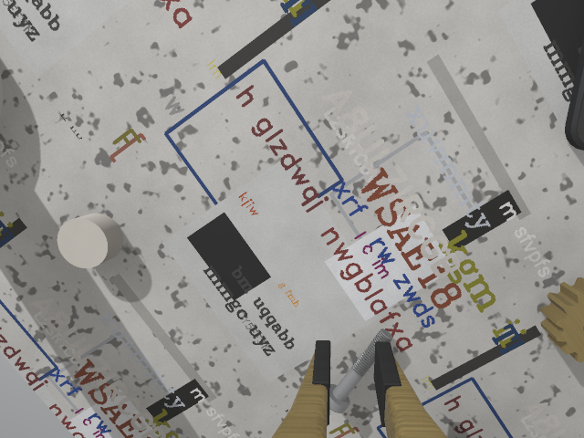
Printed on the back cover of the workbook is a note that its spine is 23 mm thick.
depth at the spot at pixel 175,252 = 209 mm
